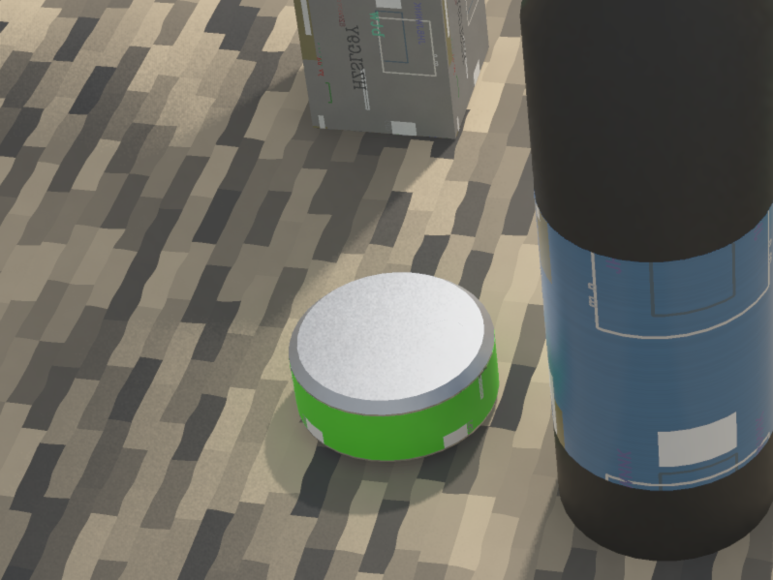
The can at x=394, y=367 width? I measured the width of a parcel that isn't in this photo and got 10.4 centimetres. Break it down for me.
Distance ~ 99.9 cm
Edges: (291, 377), (496, 356)
Size in the image = sqrt((496 - 291)**2 + (377 - 356)**2) = 206 px
Focal length ~ 2460 px
Physical size = distance * size in the image / focal length = 99.9 * 206 / 2460 = 8.4 cm
